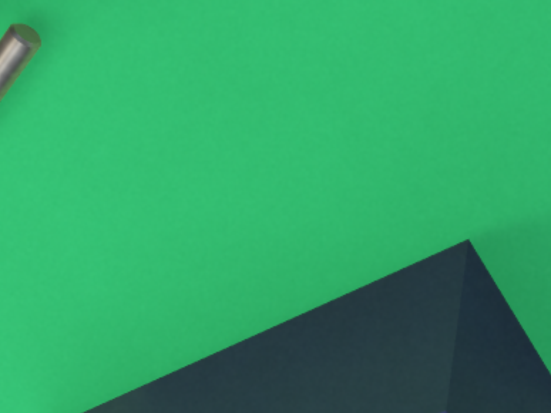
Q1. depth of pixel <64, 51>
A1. 14.8 centimetres

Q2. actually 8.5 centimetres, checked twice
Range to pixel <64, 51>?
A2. 8.5 centimetres

